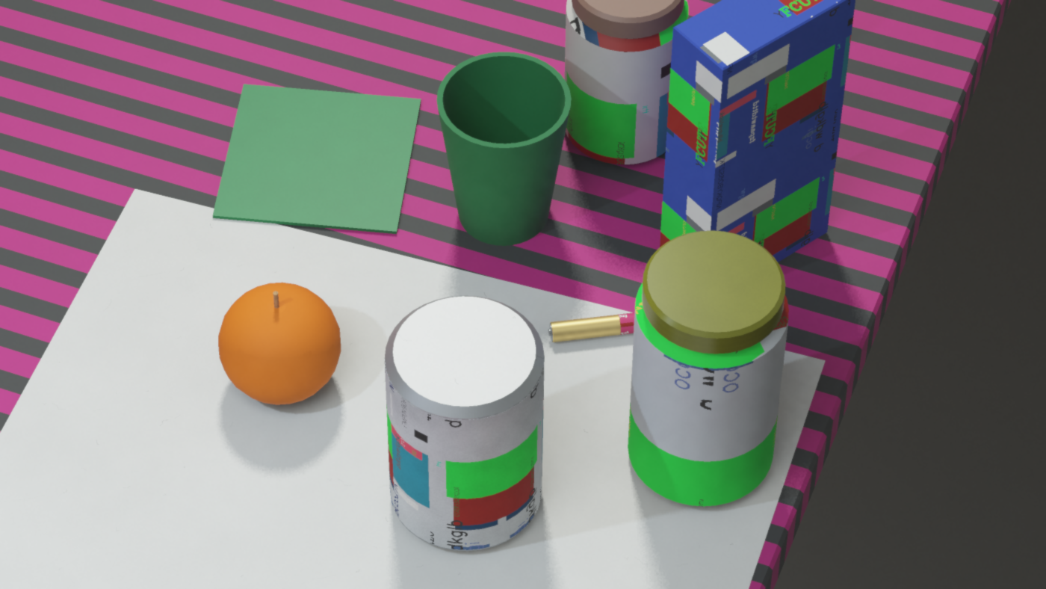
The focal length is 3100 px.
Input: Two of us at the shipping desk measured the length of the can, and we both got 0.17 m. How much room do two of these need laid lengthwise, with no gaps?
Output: 0.34 m.
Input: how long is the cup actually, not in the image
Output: 0.14 m.
